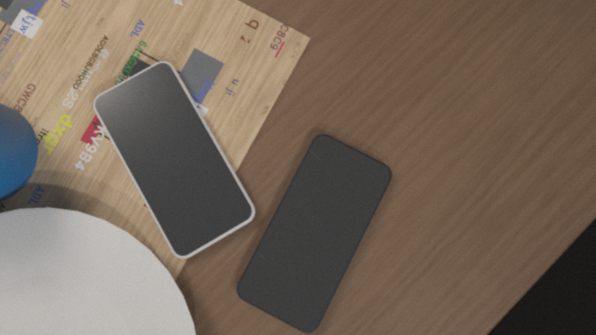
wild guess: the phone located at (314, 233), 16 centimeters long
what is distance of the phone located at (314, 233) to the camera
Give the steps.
Real size ≈ 14.7 cm
Opposite edges: (272, 315), (357, 150)
Size in pixels = √((357 - 272)² + (315 - 150)²) = 186 px
Focal length ≈ 550 px
Depth = focal length · real size / size in pixels = 550 · 14.7 / 186 = 43.5 cm
